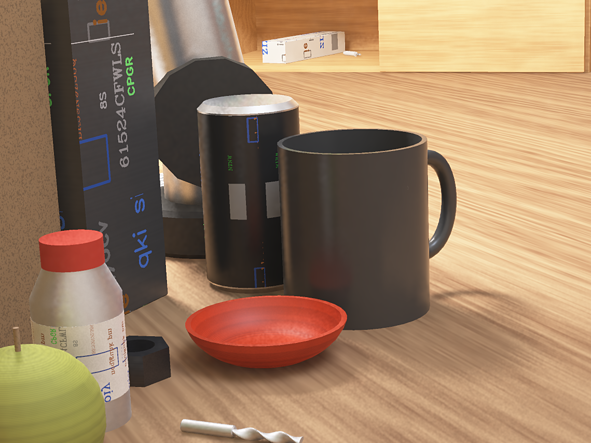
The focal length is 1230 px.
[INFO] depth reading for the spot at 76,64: 703 millimeters
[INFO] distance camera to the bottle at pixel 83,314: 570 millimeters
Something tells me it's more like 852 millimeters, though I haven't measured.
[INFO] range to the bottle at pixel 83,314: 570 millimeters
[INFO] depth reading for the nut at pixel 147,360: 641 millimeters
